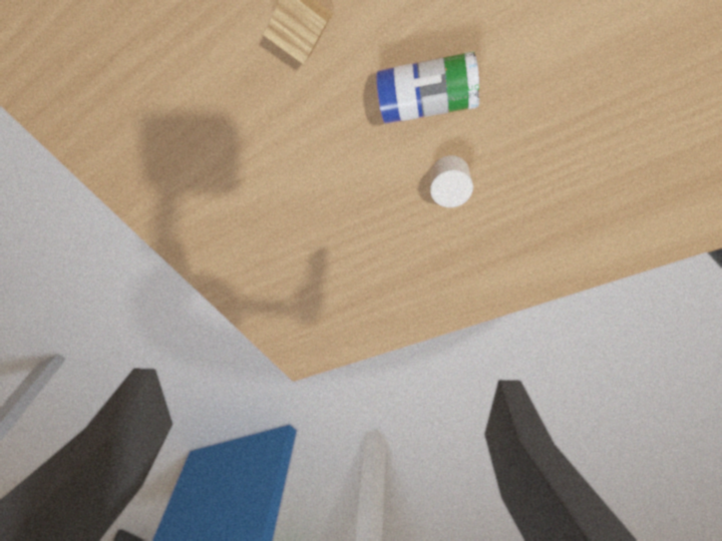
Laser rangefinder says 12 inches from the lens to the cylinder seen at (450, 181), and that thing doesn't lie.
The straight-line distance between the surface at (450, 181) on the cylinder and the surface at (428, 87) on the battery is 2.8 inches.
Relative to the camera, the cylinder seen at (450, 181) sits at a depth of 12 inches.
